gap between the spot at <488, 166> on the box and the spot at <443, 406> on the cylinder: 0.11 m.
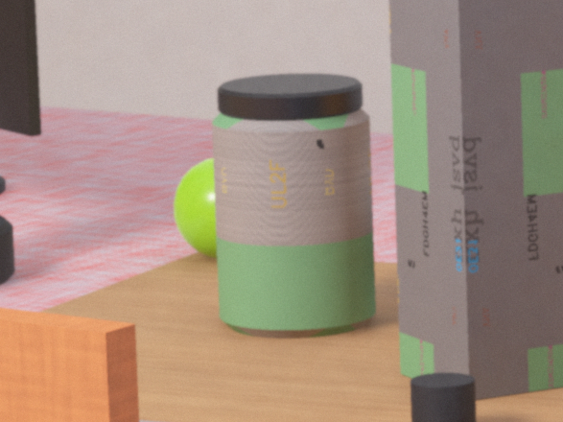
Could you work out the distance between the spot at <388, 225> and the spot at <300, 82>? 0.26 m.
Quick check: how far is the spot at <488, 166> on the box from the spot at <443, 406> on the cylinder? 0.11 m.
